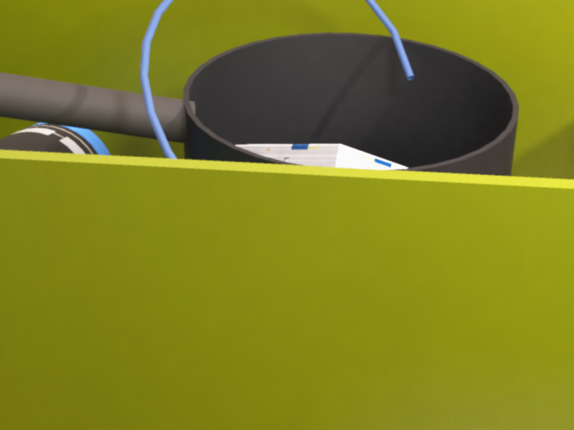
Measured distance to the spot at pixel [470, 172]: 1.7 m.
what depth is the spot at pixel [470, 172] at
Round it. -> The camera is 1.7 m from the spot at pixel [470, 172].
